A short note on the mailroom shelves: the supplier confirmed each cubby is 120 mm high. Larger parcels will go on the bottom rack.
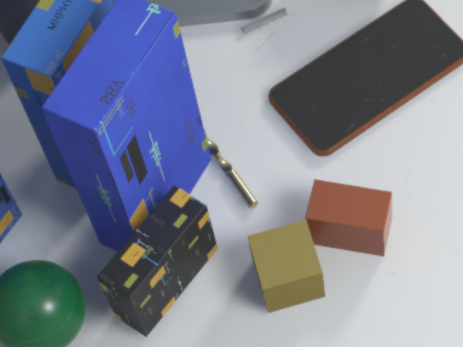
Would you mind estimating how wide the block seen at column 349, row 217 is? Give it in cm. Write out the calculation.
Depth ~ 96.4 cm
Opposite edges: (307, 210), (389, 224)
Span in pixels = sqrt((389 - 307)**2 + (224 - 210)**2) = 83 px
Focal length ~ 1380 px
Physical span = depth * span in pixels / focal length = 96.4 * 83 / 1380 = 5.8 cm
